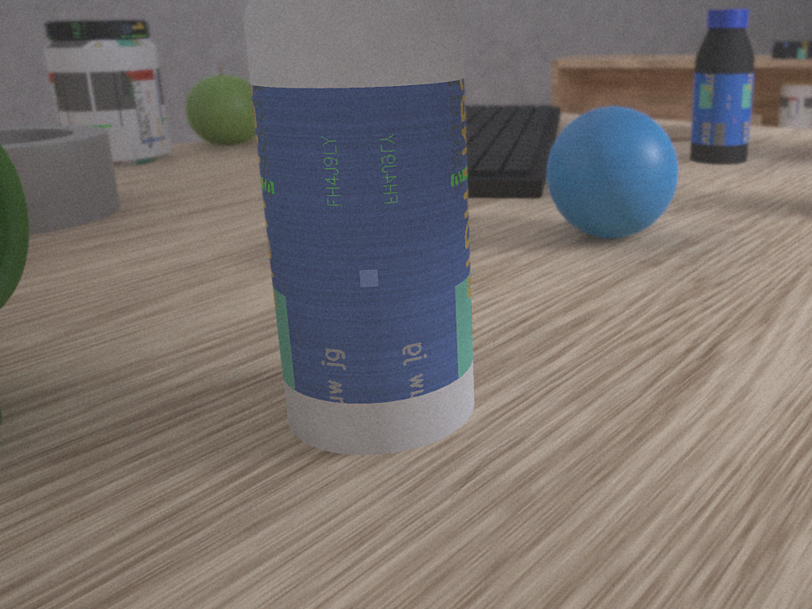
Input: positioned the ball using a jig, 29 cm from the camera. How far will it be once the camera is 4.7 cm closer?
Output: 24.3 cm.
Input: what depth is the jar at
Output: 48.4 cm.
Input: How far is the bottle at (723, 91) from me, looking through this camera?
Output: 46.5 cm.
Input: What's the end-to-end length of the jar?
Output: 8.9 cm.
